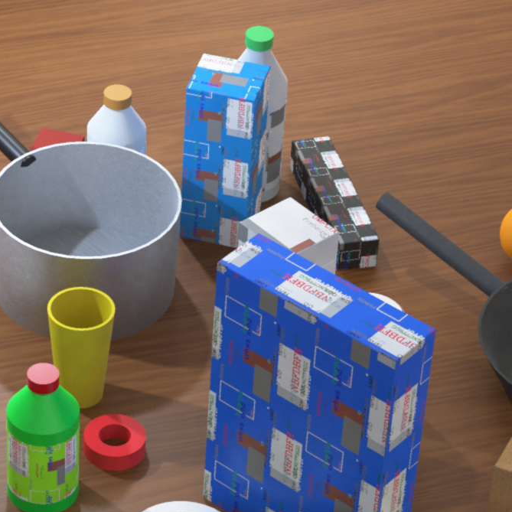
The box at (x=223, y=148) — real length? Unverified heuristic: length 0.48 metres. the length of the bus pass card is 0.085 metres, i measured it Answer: I make the box at (x=223, y=148) about 0.21 metres.
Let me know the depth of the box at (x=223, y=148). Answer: Around 2.61 metres.
